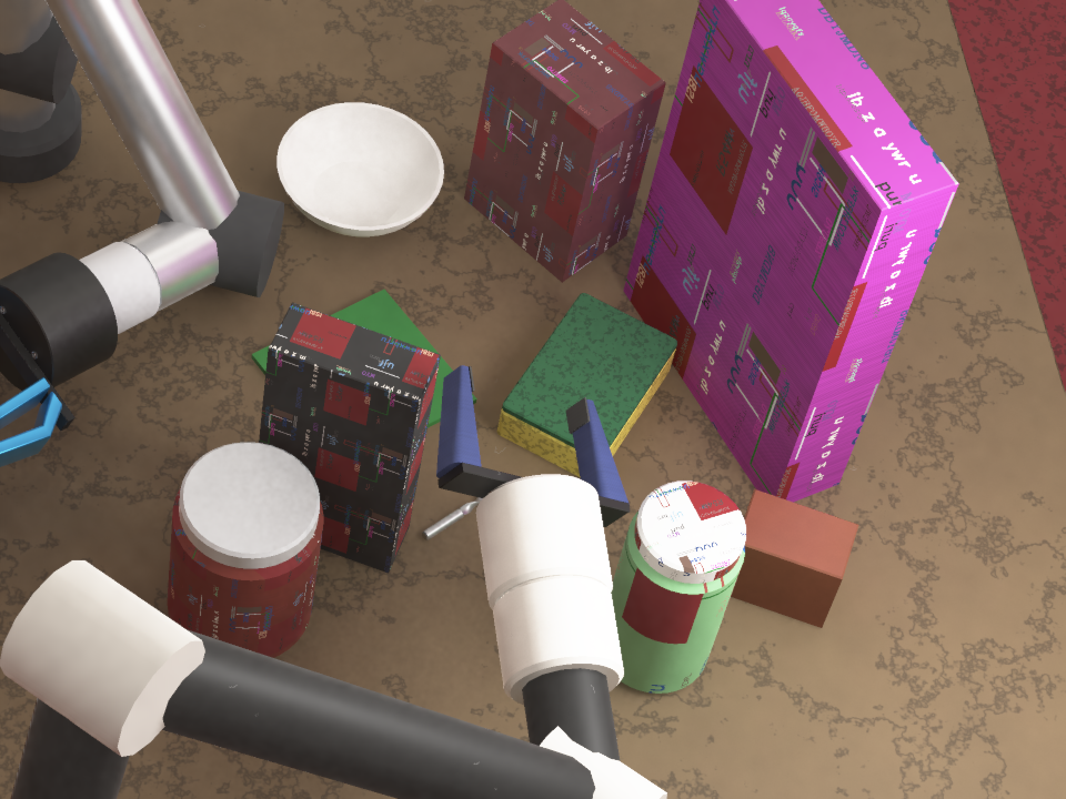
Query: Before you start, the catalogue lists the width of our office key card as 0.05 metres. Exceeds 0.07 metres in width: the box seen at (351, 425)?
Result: Yes
